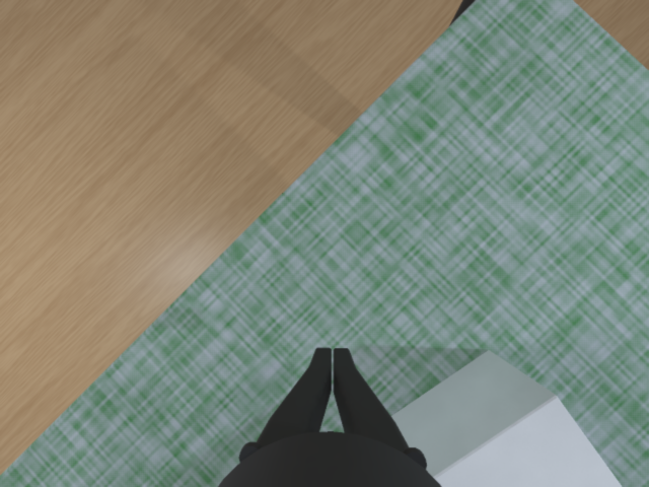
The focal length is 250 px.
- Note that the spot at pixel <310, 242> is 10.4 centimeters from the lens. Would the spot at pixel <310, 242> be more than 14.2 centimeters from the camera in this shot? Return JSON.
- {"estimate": false}
